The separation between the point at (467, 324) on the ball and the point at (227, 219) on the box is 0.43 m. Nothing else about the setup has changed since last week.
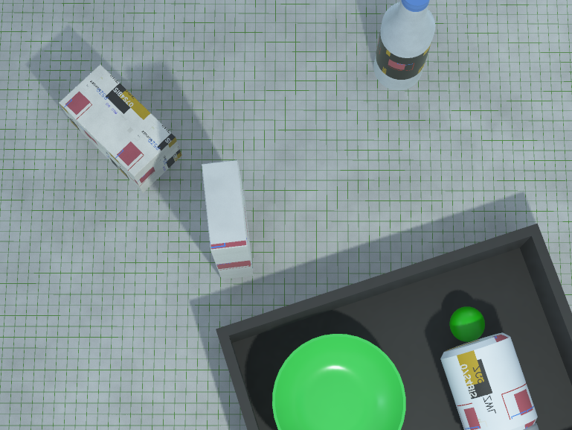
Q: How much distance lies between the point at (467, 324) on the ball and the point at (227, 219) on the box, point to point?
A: 0.43 m
